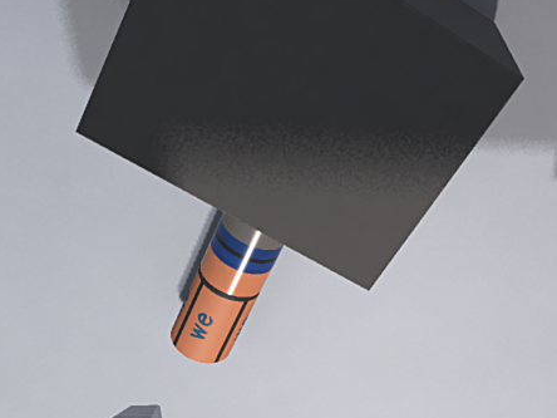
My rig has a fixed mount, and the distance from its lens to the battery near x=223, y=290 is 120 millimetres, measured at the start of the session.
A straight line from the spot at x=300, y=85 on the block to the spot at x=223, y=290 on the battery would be 51 millimetres long.
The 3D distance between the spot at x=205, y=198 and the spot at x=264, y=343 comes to 58 millimetres.
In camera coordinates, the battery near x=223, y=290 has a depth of 120 millimetres.
